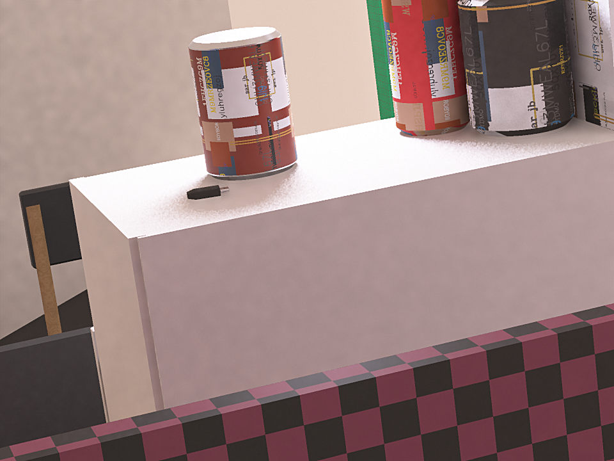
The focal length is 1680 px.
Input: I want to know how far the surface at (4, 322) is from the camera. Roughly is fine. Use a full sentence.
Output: The z-distance from the camera to the surface at (4, 322) is 530 cm.
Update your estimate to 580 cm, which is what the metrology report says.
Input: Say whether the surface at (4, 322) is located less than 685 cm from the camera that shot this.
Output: Yes
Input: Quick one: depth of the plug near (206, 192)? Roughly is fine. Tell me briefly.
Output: The plug near (206, 192) sits 140 cm from the camera.
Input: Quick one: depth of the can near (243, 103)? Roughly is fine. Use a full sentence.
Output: In camera coordinates, the can near (243, 103) has a depth of 142 cm.
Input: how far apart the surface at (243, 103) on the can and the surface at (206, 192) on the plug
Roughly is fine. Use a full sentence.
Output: Measured in 3D, the distance from the surface at (243, 103) on the can to the surface at (206, 192) on the plug is 9 cm.
